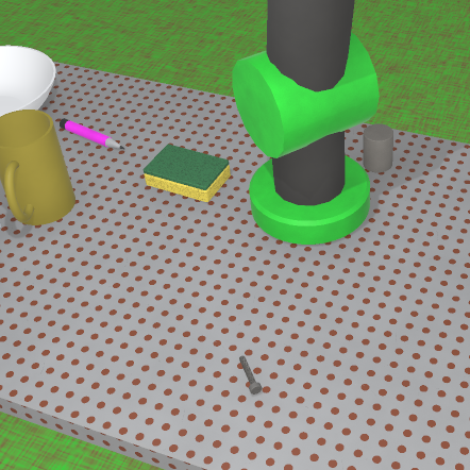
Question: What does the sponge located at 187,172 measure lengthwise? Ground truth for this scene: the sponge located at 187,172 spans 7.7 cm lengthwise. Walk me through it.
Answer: Real size = 7.7 cm, as given
There's nothing to calculate: the length is 7.7 cm.
